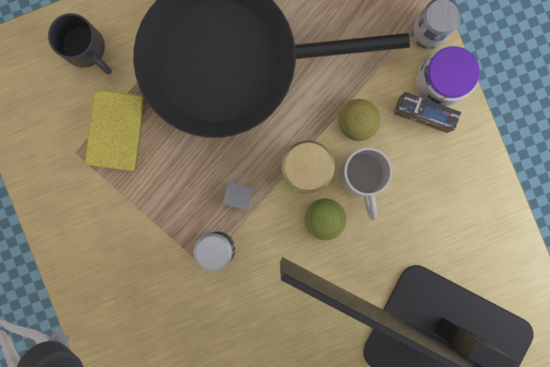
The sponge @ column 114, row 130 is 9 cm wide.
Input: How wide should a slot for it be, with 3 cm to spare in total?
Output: 12 cm
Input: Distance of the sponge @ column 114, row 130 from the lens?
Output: 178 cm
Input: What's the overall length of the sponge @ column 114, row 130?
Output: 13 cm
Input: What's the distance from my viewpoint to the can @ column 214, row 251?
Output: 165 cm
